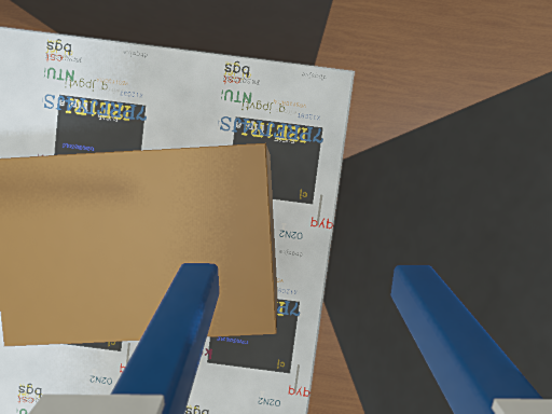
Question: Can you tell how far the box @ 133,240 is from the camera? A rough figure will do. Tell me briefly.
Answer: Close to 24 centimeters.

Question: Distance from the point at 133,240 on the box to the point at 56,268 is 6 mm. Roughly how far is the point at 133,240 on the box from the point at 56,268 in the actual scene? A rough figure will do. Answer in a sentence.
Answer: That 6 mm doesn't fit this picture. I'd estimate 6 centimeters.

